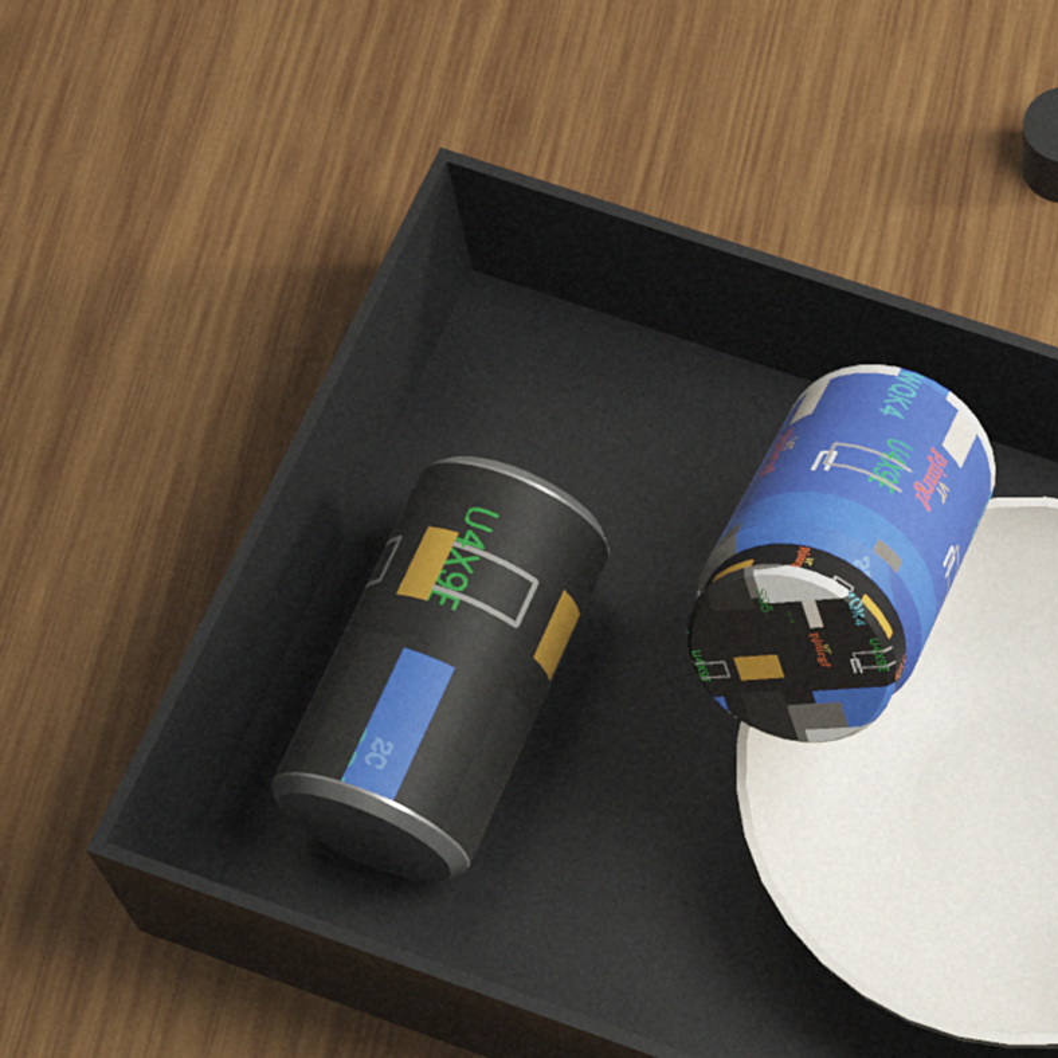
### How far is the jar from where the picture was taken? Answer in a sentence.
It's roughly 95.3 cm from the lens.

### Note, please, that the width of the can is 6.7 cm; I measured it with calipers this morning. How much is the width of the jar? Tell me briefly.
6.8 cm

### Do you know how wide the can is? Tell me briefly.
6.7 cm

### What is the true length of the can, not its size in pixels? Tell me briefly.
13.8 cm end to end.

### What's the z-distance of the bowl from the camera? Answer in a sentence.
That's 111.8 cm.

